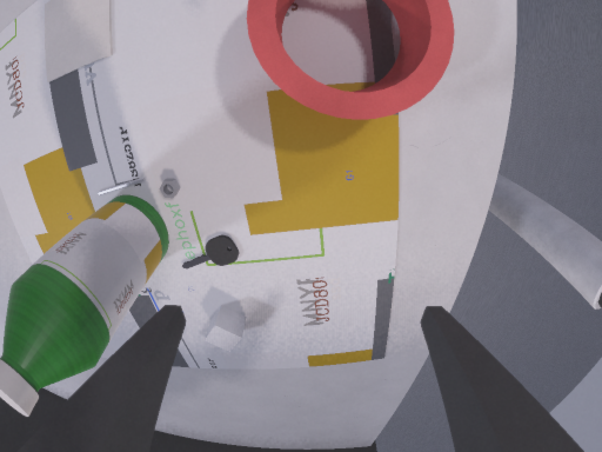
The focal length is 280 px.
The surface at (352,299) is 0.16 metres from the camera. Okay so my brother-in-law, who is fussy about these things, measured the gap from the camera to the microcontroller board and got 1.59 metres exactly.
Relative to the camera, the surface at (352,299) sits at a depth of 0.16 metres.
